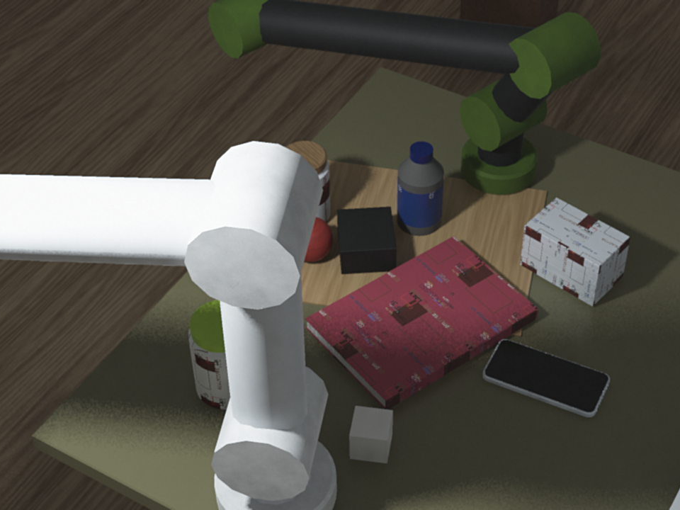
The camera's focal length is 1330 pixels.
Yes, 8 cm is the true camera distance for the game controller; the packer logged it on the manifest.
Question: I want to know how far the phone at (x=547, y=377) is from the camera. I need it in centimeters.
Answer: 157.9

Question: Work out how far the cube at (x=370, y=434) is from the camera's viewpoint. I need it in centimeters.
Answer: 148.2

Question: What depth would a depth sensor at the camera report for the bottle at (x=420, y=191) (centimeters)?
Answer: 170.5

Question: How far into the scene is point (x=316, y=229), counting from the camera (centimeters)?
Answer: 169.7

